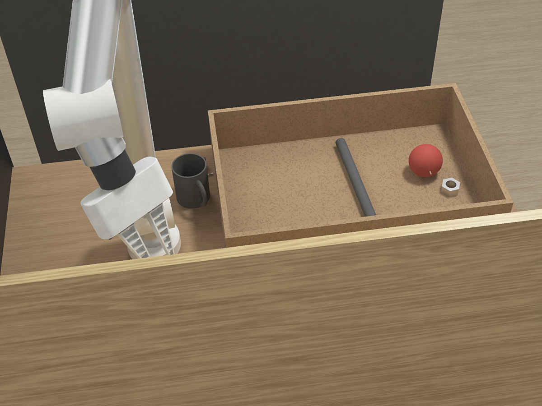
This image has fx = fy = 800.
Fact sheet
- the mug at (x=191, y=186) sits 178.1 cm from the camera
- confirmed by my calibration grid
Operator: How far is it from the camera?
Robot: According to the information above, 178.1 cm.
